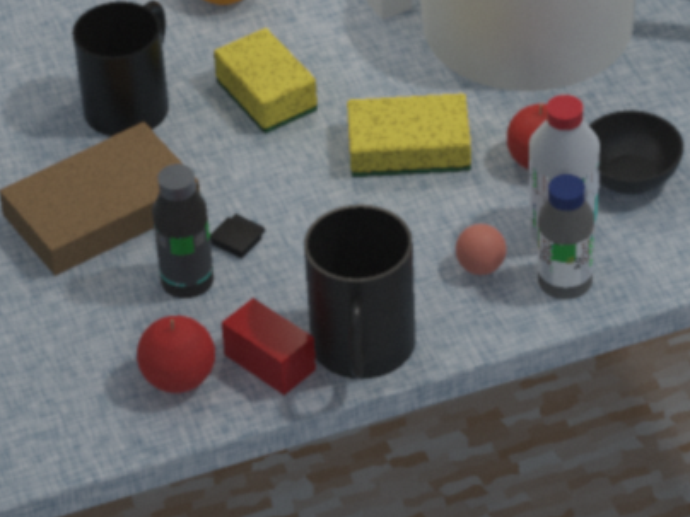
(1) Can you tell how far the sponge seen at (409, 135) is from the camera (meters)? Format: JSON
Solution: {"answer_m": 2.52}
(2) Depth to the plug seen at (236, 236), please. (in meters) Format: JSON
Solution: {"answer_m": 2.48}
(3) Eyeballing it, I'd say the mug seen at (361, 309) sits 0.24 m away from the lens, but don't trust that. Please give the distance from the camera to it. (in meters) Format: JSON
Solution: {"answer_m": 2.29}
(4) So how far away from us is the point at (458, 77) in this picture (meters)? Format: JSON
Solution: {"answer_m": 2.62}
